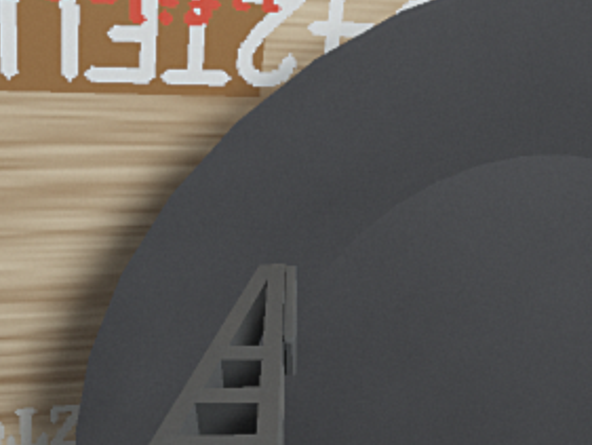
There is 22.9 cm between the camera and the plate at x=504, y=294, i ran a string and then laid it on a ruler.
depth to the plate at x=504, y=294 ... 22.9 cm.
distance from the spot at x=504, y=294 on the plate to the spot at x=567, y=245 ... 2 cm.
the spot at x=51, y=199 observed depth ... 19.1 cm.
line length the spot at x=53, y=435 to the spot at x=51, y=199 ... 6 cm.
